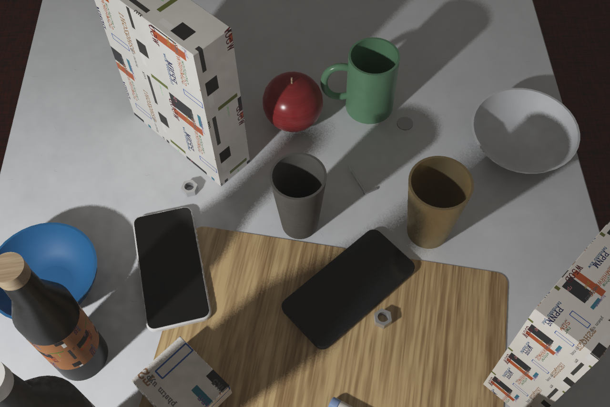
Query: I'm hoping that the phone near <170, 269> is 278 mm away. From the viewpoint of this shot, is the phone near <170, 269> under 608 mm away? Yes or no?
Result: No
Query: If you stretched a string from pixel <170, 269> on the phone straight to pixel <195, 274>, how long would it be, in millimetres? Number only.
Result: 31
